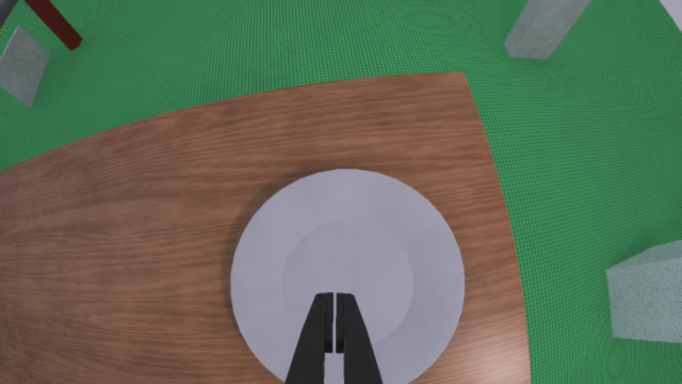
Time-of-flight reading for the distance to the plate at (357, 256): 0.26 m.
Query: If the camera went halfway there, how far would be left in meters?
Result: That comes to 0.13 m.
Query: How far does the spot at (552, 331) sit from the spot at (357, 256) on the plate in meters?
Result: I get 1.138 m.
